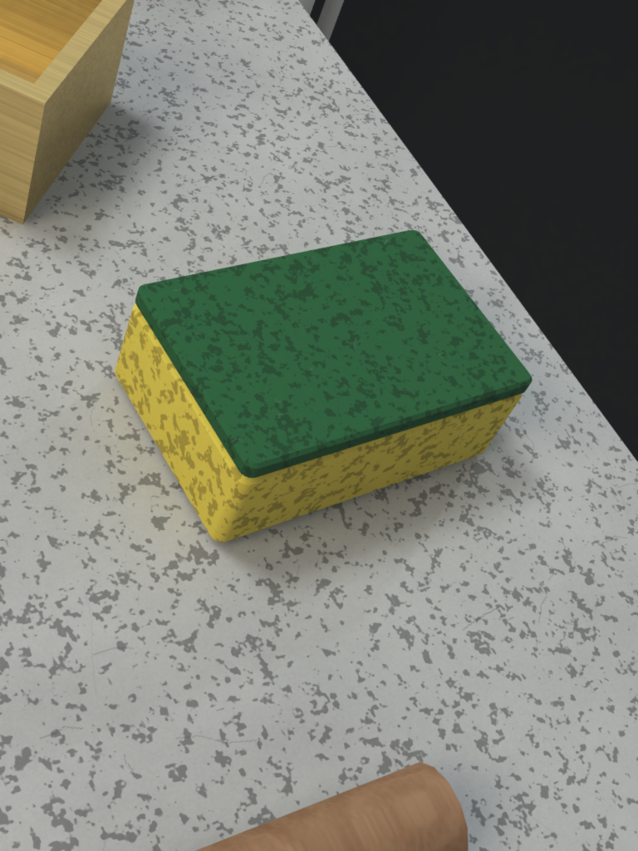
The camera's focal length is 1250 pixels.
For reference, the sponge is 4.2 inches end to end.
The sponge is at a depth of 13.4 inches.
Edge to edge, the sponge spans 2.9 inches.
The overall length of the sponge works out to 4.2 inches.
